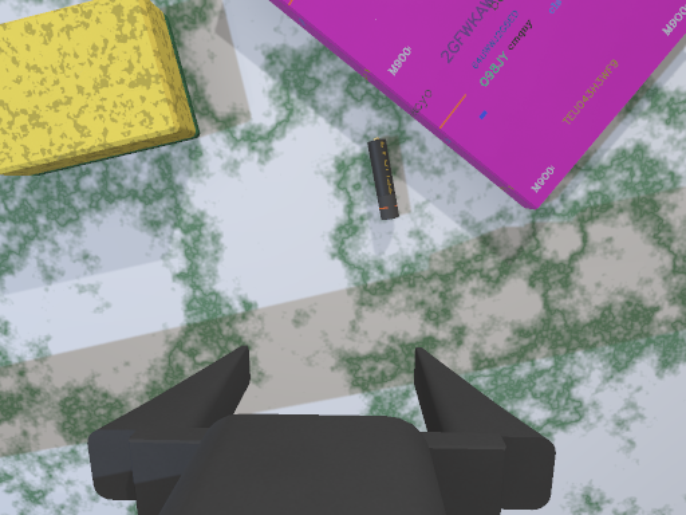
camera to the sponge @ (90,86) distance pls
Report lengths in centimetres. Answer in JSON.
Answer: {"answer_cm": 20}
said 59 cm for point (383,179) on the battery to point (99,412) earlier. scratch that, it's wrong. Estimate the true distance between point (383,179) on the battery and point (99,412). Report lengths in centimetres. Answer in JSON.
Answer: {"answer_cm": 23}
